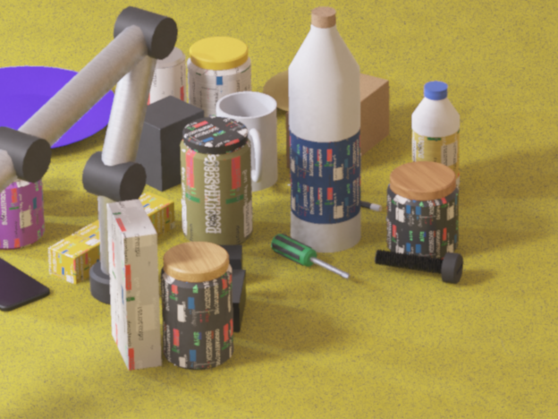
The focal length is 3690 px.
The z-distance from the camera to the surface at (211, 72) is 4.87 metres.
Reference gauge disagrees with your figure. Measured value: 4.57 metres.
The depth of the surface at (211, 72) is 4.57 metres.
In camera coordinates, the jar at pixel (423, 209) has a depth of 4.27 metres.
